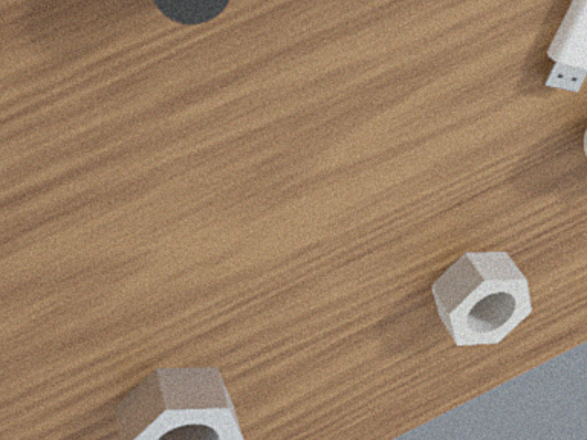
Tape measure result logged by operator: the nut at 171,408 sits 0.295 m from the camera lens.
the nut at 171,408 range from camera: 0.295 m.
